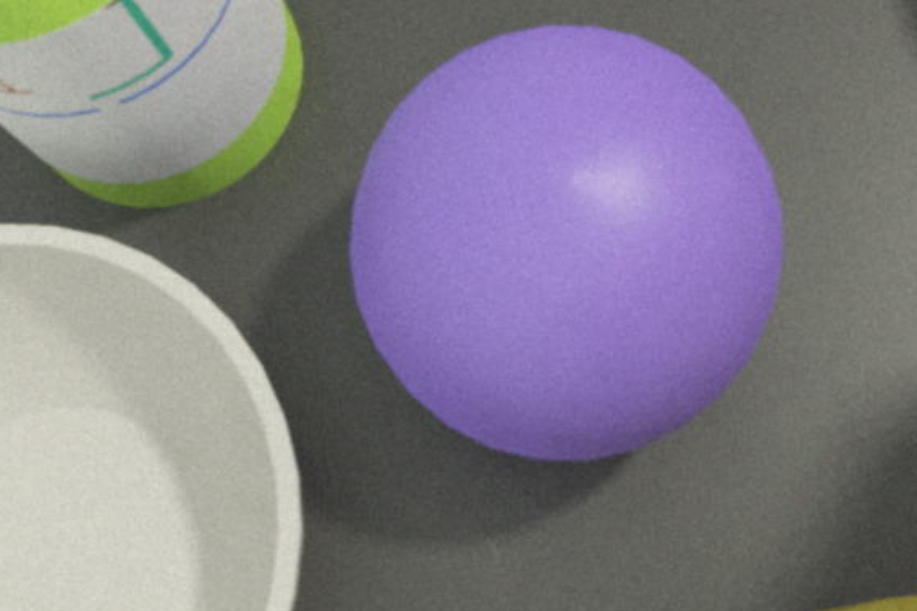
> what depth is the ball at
19.2 centimetres
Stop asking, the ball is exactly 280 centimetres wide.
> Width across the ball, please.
Roughly 6.2 centimetres. The 280 centimetres figure must have the wrong number or unit.
